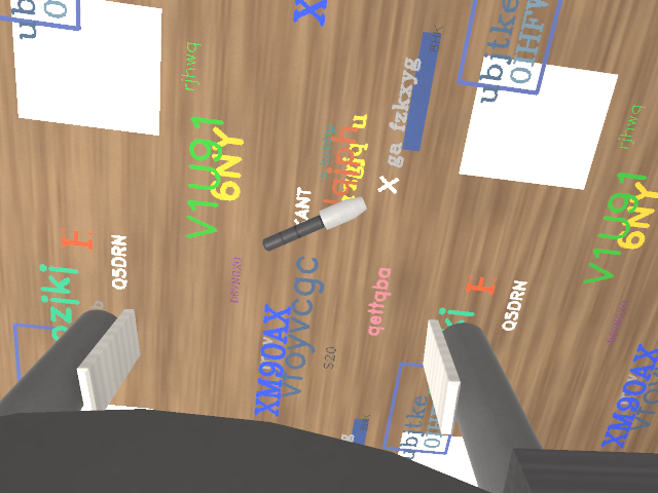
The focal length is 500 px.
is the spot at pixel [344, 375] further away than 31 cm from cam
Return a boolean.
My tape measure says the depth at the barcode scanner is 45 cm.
false
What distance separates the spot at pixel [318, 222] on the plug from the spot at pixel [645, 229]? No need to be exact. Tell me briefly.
Somewhere around 16 cm.
